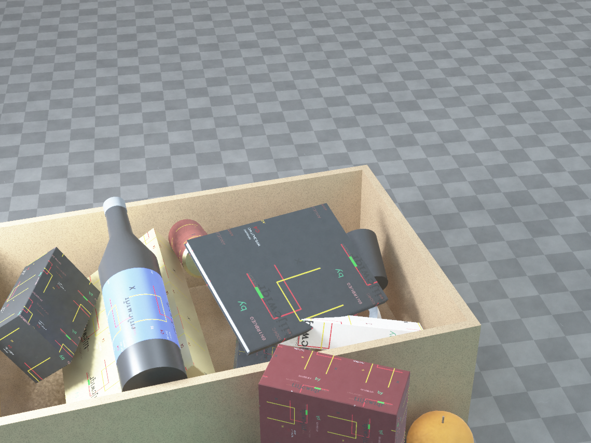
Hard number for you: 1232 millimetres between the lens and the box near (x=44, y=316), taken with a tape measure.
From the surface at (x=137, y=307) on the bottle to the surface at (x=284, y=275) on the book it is 226 millimetres.
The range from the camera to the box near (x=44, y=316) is 1232 millimetres.
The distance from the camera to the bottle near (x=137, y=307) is 1150 millimetres.
